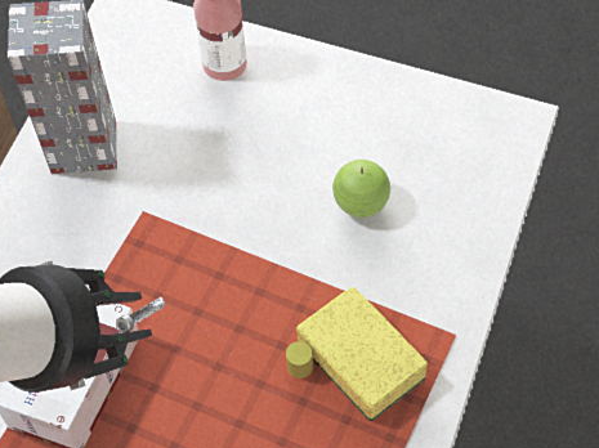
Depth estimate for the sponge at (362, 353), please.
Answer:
1155 mm.
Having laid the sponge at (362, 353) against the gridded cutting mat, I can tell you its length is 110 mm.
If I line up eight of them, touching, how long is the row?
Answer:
880 mm.
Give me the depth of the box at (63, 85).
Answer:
1122 mm.
